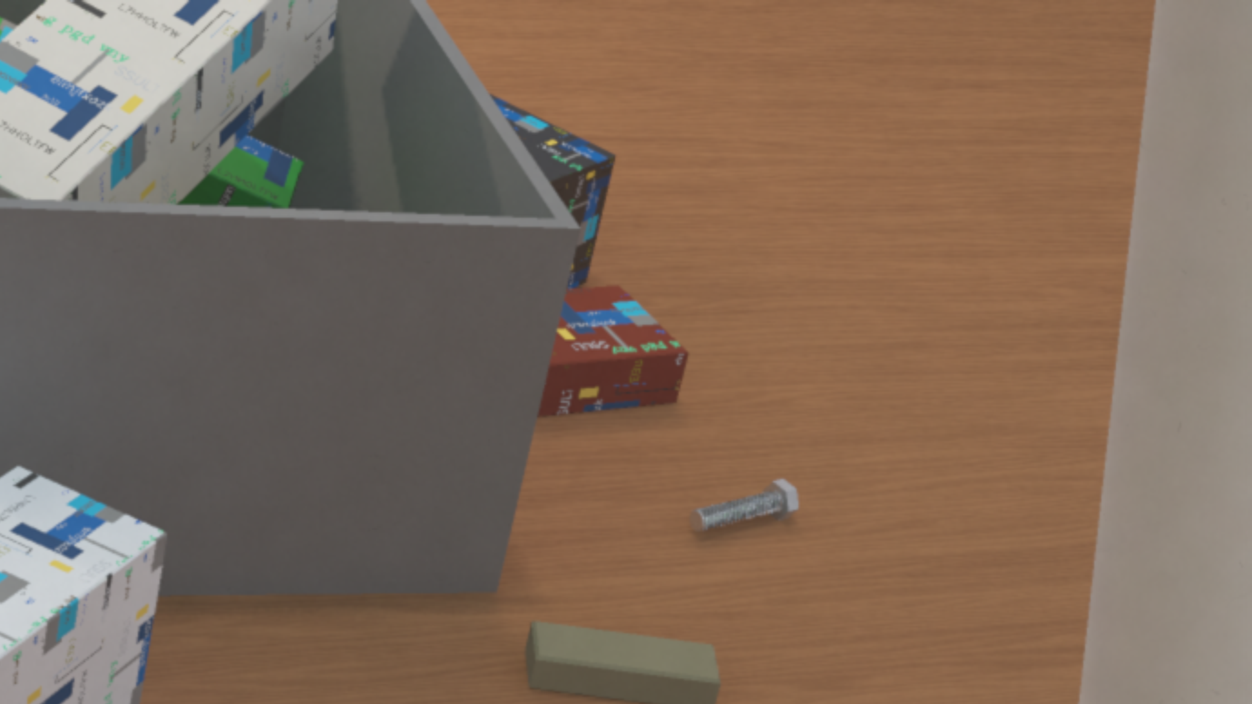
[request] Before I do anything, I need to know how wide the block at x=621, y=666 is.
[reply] Roughly 0.028 m.
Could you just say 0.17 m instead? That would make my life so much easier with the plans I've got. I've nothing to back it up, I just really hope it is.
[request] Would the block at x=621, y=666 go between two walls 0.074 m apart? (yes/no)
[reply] yes
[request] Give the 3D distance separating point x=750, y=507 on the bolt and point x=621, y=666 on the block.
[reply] Approximately 0.164 m.
